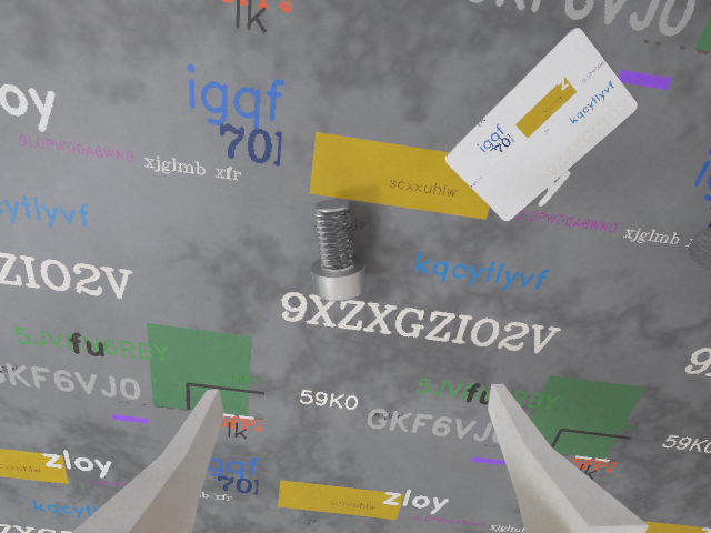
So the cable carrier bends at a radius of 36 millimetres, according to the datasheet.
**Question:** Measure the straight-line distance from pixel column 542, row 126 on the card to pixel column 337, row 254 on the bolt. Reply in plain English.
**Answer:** ~127 millimetres

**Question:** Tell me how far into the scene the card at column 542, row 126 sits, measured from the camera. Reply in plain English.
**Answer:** Depth: 220 millimetres.

